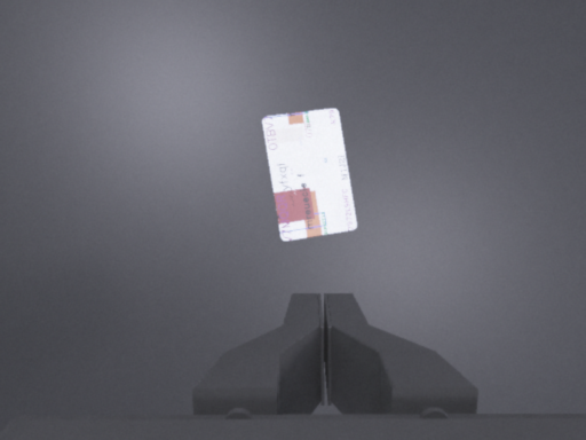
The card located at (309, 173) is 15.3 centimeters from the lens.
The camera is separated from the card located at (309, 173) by 15.3 centimeters.
